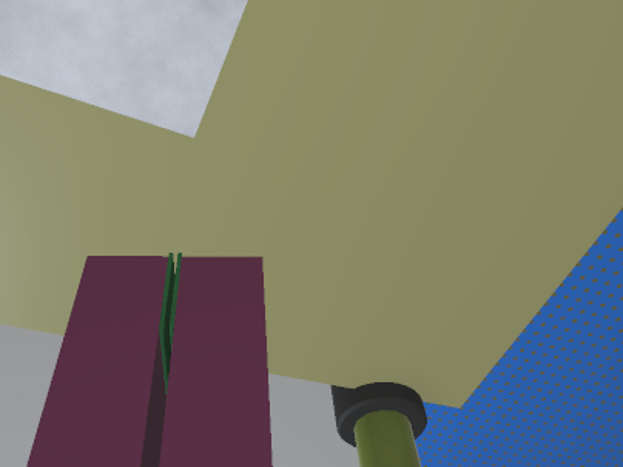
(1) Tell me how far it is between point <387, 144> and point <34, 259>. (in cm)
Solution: 30
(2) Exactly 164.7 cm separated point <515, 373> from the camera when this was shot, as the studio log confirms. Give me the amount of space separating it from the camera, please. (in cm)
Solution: 164.7
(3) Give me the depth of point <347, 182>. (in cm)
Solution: 45.2
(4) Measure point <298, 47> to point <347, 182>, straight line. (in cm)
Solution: 11.4
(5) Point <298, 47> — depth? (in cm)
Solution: 38
